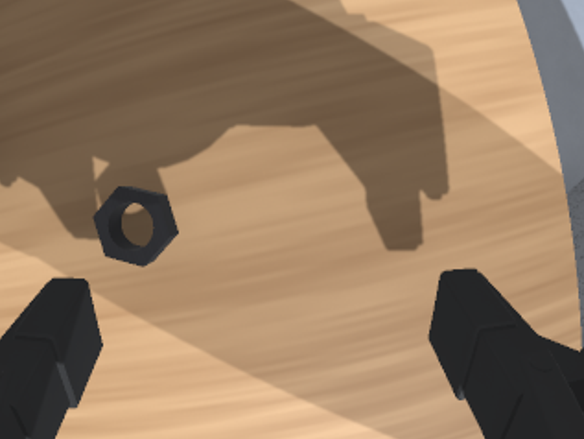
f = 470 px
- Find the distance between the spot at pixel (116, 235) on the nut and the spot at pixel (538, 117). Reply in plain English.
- I get 127 mm.
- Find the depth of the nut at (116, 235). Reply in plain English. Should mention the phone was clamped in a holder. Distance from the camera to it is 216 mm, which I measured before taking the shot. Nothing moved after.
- The answer is 216 mm.
